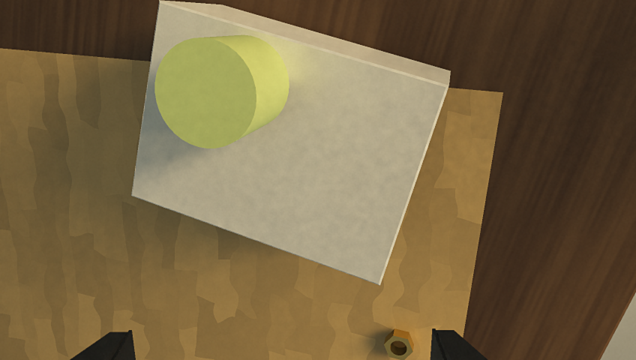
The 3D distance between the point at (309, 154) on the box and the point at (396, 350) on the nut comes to 13 centimeters.
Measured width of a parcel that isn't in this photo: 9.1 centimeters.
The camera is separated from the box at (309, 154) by 19.4 centimeters.
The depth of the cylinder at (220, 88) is 15.9 centimeters.
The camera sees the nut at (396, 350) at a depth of 26.9 centimeters.
